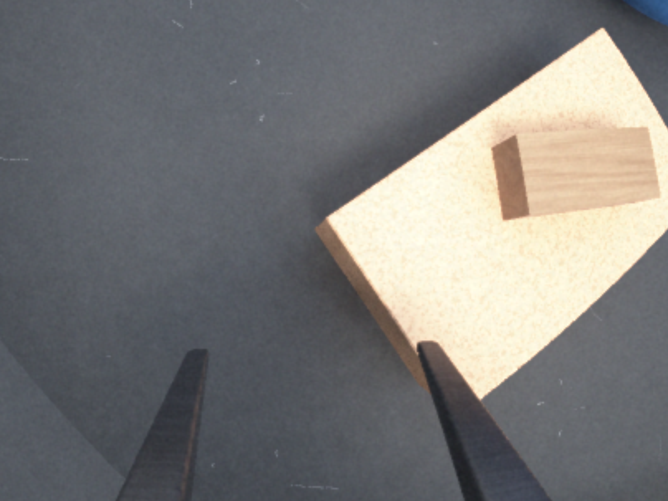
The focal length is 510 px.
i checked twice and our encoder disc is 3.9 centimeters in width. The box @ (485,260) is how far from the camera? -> 19.5 centimeters
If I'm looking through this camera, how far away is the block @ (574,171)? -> 17.6 centimeters
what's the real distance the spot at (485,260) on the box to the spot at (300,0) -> 16.6 centimeters
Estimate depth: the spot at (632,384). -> 26.7 centimeters
